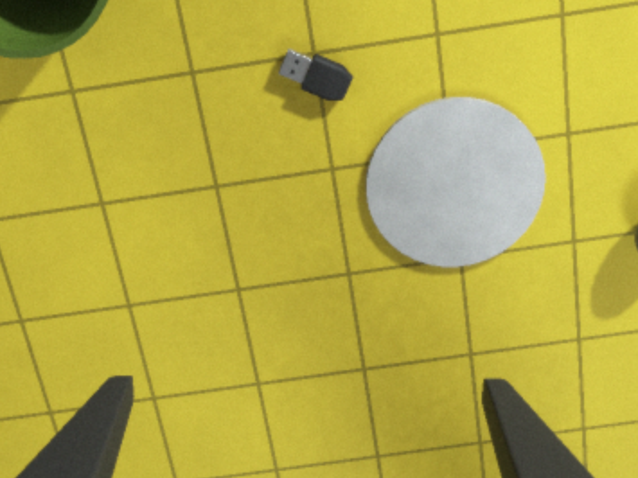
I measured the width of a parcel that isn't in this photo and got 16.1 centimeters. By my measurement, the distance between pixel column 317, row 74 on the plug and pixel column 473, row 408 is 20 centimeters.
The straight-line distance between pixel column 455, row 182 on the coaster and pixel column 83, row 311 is 19.5 centimeters.
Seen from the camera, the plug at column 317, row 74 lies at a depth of 39.2 centimeters.
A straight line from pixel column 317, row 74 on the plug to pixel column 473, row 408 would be 20 centimeters long.
